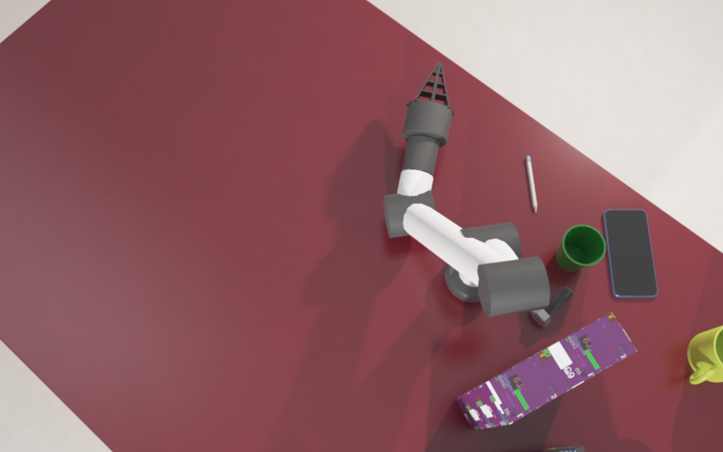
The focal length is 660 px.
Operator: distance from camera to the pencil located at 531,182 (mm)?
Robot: approximately 1220 mm
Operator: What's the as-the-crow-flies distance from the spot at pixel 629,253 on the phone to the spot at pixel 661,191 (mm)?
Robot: approximately 967 mm
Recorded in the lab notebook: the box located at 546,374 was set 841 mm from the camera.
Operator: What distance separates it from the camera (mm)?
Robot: 841 mm
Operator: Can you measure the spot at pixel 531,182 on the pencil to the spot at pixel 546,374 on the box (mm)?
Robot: approximately 470 mm
